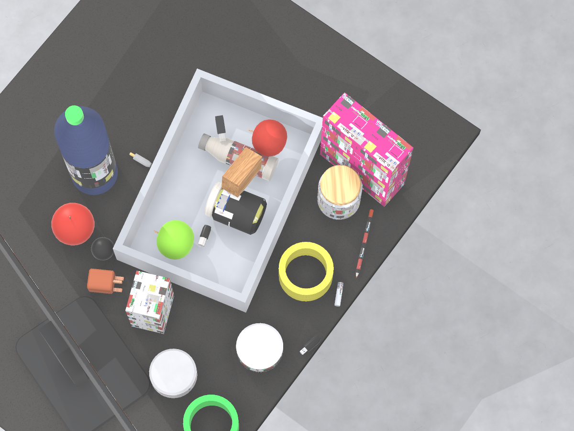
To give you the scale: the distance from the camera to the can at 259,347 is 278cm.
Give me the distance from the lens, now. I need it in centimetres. 278 cm
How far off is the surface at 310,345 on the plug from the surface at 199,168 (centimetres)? 40 cm
